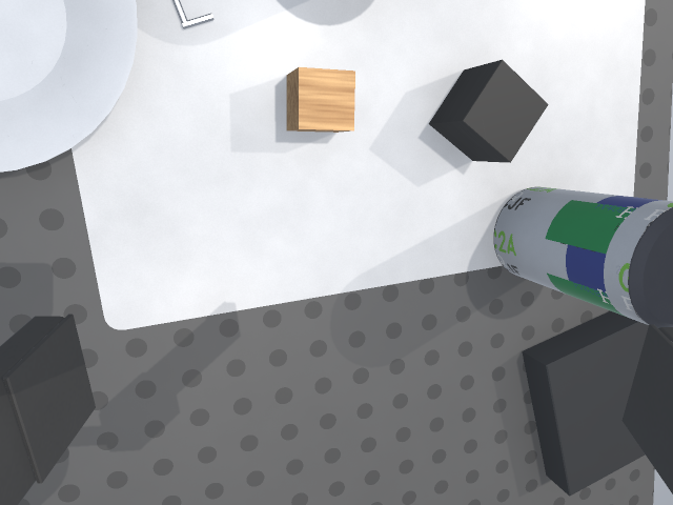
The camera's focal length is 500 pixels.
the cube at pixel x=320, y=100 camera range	27.1 cm
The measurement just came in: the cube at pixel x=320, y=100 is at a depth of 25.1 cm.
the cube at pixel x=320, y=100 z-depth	25.1 cm
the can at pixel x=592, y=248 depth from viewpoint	25 cm
